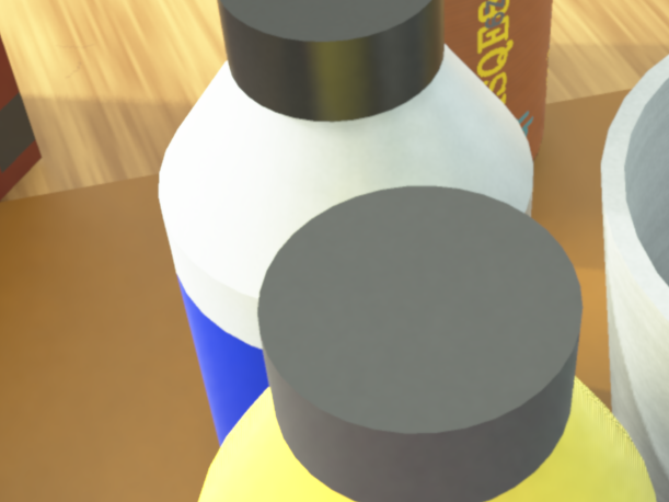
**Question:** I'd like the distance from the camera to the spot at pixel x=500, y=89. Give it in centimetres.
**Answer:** Around 27 centimetres.

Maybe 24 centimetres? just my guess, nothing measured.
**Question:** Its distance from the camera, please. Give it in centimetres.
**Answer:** It's 27 centimetres away.

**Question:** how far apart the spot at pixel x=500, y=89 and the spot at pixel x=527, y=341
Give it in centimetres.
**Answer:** Straight line: 16.4 centimetres.

